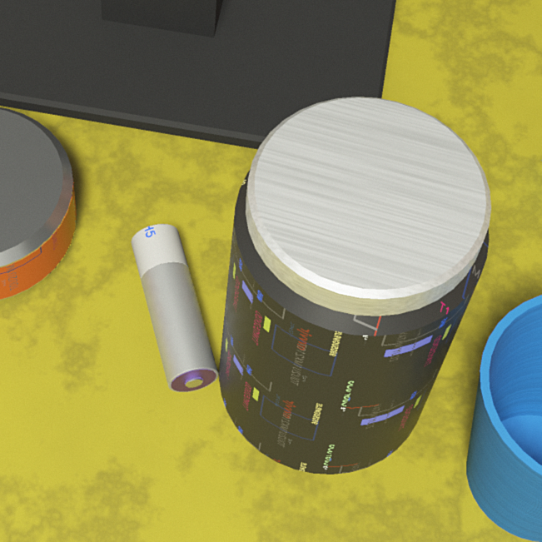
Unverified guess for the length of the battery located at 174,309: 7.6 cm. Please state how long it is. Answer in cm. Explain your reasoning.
Depth ≈ 53.5 cm
Endpoints: (153, 226), (196, 390)
Apparent size = sqrt((196 - 153)^2 + (390 - 226)^2) = 170 px
Focal length ≈ 1290 px
True size = depth * apparent size / focal length = 53.5 * 170 / 1290 = 7.1 cm
